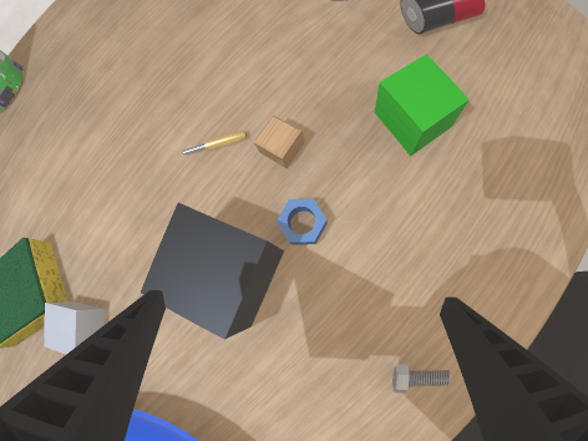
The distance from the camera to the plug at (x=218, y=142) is 8.9 inches.
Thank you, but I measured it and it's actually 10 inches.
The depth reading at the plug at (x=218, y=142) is 10 inches.
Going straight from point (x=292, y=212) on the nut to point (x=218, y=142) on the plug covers 3.1 inches.
